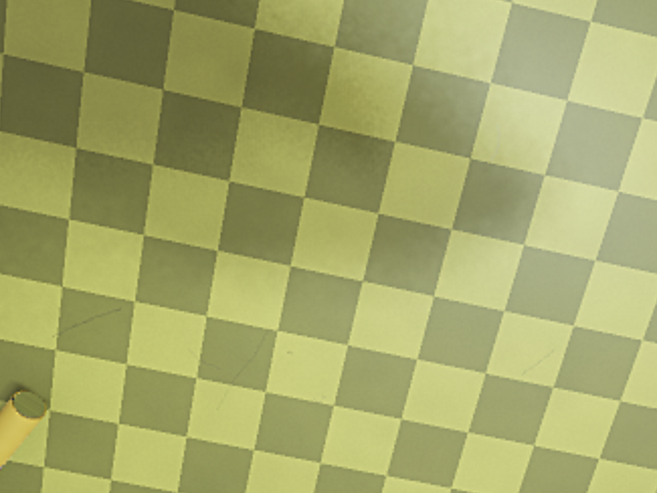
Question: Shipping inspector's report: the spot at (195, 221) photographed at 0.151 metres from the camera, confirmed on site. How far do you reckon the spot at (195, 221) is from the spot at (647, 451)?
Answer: 0.109 metres

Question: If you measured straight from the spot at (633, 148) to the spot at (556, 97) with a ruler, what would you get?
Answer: 0.018 metres

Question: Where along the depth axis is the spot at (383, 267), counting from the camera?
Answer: 0.151 metres

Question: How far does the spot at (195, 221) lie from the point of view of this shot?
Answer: 0.151 metres

